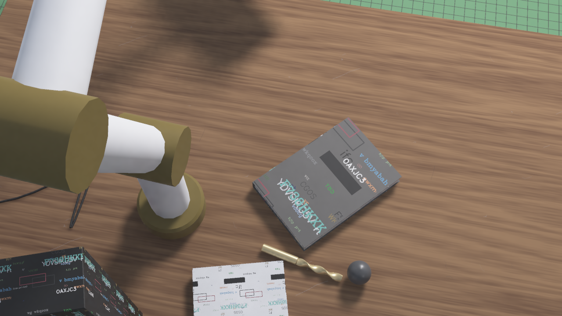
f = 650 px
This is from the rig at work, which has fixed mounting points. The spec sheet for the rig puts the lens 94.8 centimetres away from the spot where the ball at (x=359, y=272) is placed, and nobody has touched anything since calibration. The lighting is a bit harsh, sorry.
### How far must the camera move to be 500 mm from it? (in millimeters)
448 mm.

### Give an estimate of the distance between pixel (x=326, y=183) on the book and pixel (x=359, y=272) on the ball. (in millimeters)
Roughly 154 mm.

